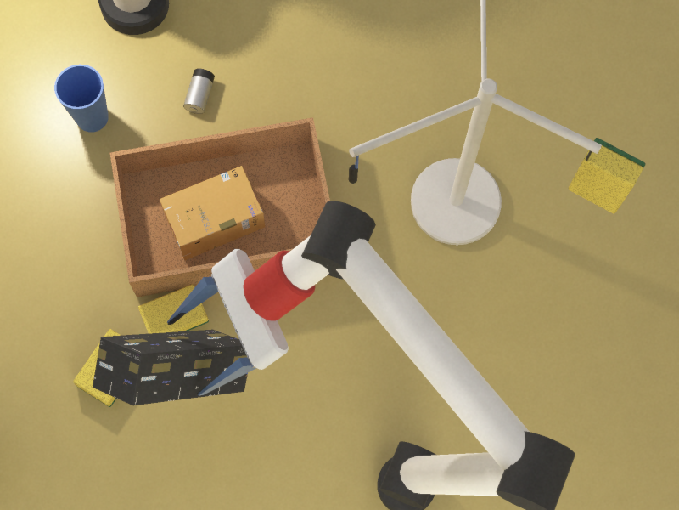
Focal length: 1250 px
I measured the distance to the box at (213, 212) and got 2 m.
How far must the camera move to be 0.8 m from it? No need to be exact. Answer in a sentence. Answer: That would be 1.2 m.
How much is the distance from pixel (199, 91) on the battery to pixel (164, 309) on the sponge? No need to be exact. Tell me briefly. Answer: Straight line: 0.4 m.
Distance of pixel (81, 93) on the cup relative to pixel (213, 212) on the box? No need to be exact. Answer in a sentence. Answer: It comes to 0.3 m.
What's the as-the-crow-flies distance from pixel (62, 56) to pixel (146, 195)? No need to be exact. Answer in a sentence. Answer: I get 0.3 m.
